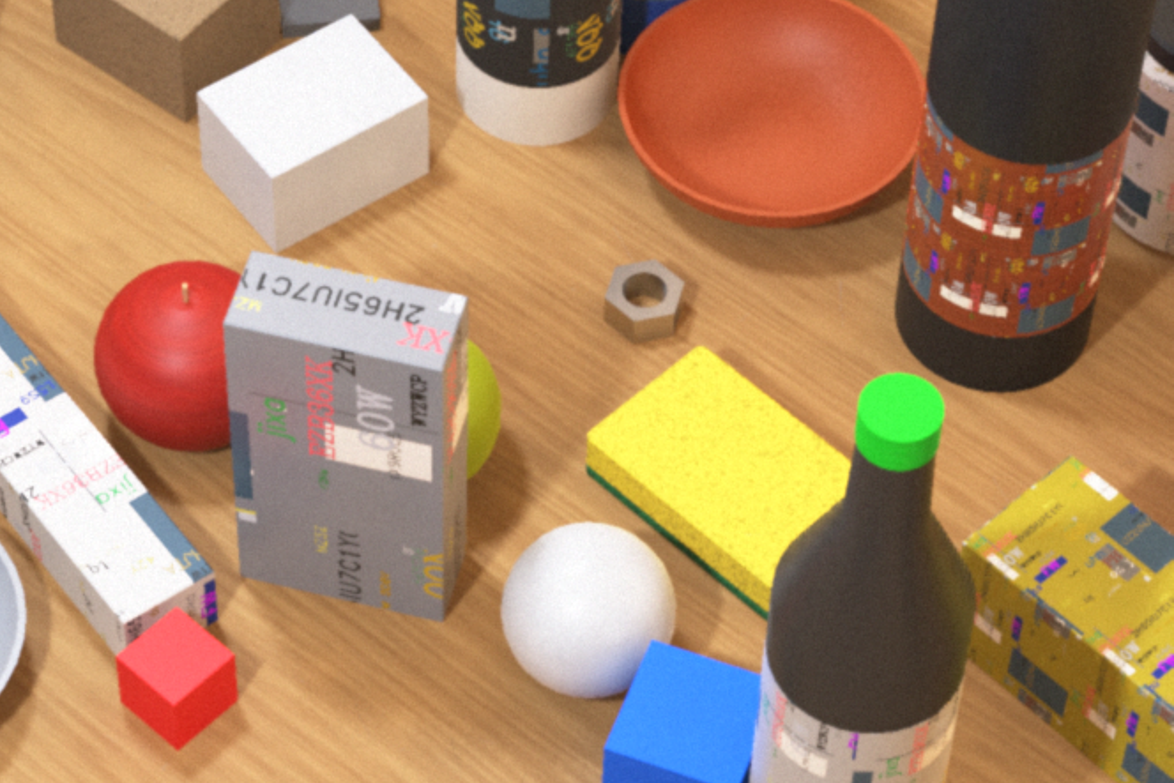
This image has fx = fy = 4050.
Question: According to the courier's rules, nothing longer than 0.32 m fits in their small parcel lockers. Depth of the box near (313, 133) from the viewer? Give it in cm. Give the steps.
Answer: True size ~ 10.3 cm
Opposite edges: (217, 183), (412, 80)
Size in the image = sqrt((412 - 217)**2 + (183 - 80)**2) = 221 px
Depth = focal length * true size / size in the image = 4050 * 10.3 / 221 = 188.8 cm
